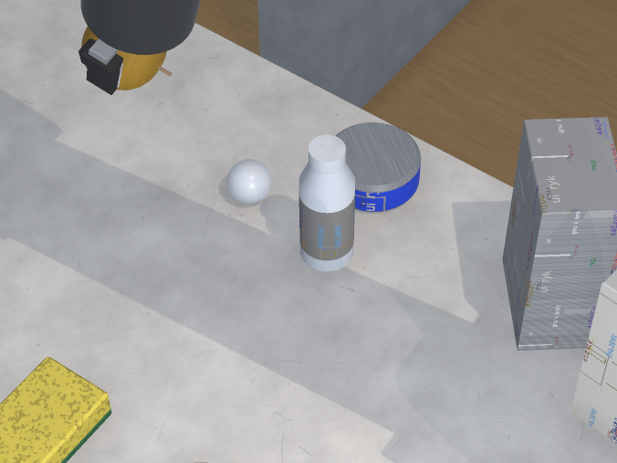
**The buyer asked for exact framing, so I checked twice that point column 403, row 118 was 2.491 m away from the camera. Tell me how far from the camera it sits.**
2.491 m

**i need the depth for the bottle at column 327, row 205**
about 1.13 m

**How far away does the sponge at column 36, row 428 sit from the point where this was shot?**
about 1.066 m

